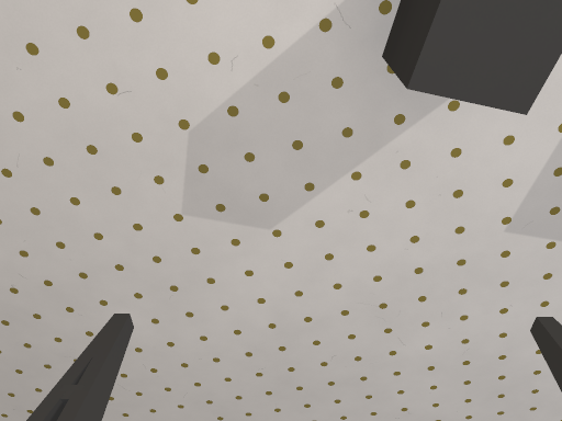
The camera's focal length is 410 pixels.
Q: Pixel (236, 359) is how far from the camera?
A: about 330 mm
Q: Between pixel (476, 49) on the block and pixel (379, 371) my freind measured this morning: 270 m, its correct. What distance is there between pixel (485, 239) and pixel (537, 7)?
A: about 154 mm
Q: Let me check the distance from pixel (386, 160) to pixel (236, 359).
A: about 203 mm
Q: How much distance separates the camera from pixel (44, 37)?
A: about 194 mm
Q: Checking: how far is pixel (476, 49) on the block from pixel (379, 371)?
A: It looks closer to 268 mm, so I'd double-check that 270 m.
